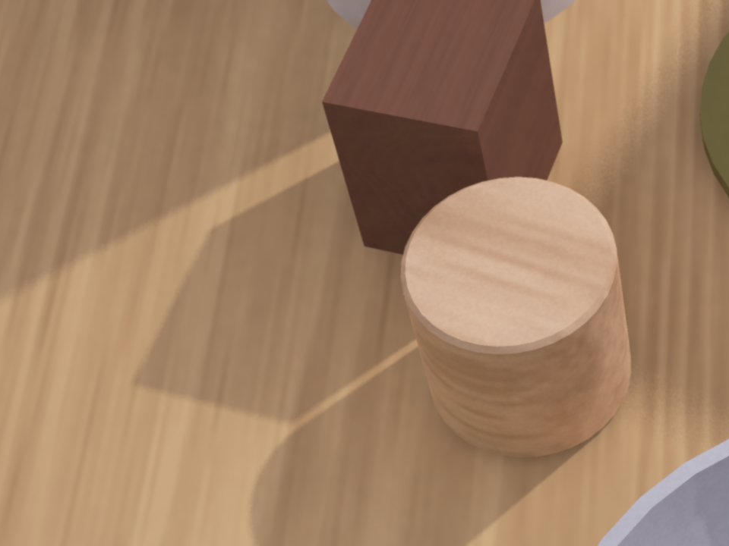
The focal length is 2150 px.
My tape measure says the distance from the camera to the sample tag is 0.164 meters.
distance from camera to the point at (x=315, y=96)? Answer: 0.509 meters
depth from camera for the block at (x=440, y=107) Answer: 0.434 meters
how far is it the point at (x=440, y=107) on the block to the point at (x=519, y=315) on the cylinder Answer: 0.049 meters
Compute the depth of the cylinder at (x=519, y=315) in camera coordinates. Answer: 0.413 meters
